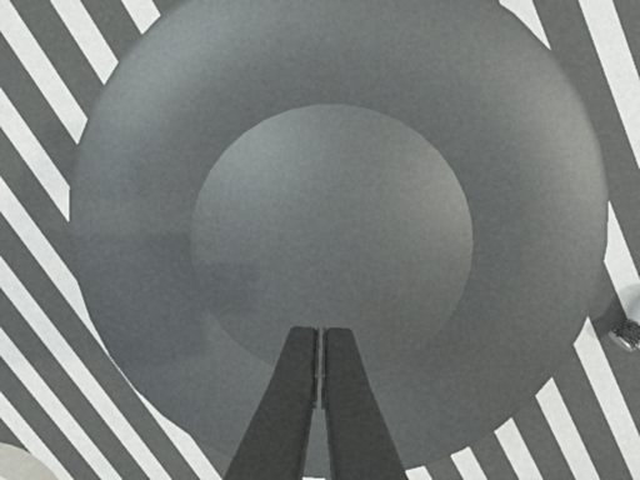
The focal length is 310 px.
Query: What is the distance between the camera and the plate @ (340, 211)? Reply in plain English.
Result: The plate @ (340, 211) has a depth from the camera of 16 cm.
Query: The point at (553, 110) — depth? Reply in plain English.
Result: Relative to the camera, the point at (553, 110) sits at a depth of 13.5 cm.
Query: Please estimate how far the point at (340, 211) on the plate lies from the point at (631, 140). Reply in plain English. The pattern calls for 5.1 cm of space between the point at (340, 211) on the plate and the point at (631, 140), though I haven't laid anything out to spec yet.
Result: Measured point to point, the point at (340, 211) on the plate and the point at (631, 140) are 14.6 cm apart.
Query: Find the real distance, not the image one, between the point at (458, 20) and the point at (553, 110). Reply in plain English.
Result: The direct distance between the point at (458, 20) and the point at (553, 110) works out to 5.7 cm.
